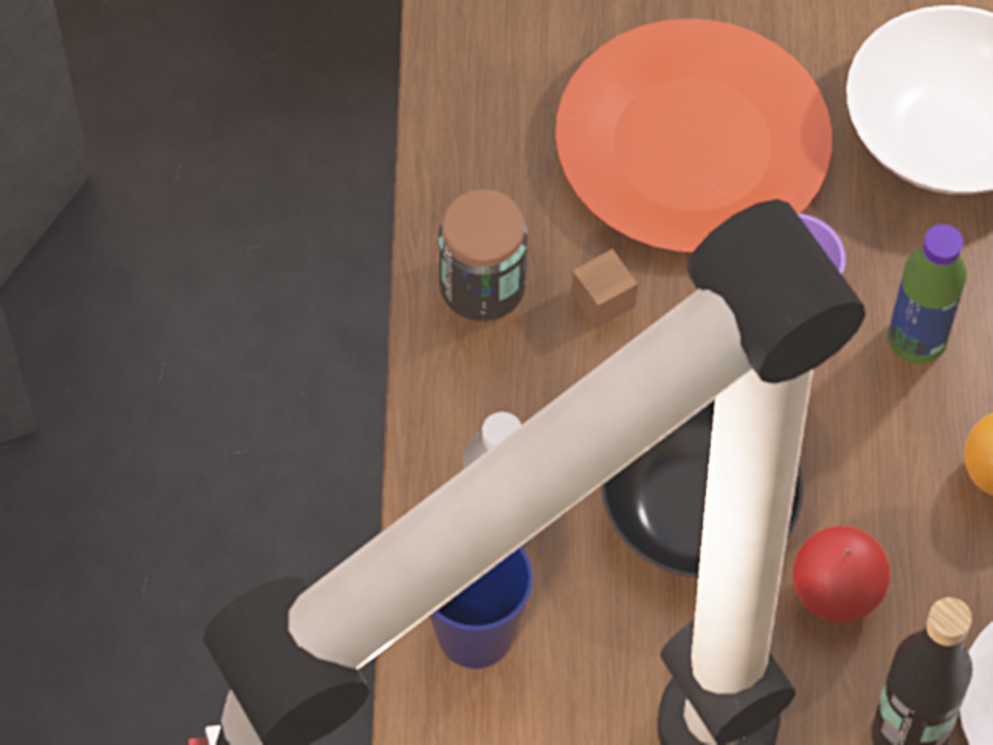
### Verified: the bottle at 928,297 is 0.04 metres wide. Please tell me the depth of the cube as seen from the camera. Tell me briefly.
1.98 metres from the camera.

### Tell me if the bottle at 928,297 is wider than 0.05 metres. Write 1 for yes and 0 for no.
0

